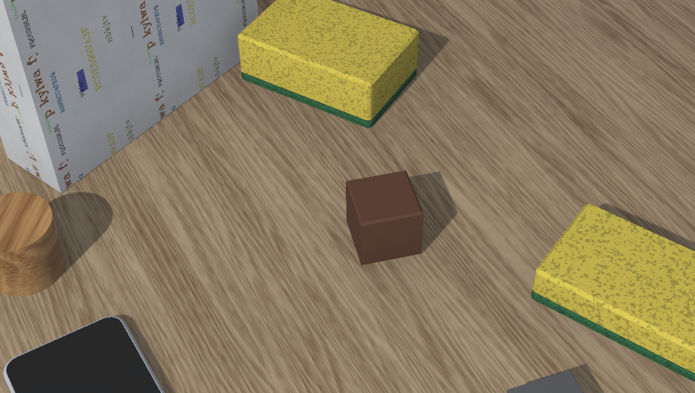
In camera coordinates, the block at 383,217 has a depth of 606 mm.
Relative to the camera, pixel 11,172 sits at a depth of 691 mm.
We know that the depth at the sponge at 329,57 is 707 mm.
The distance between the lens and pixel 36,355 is 576 mm.
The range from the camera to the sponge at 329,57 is 707 mm.
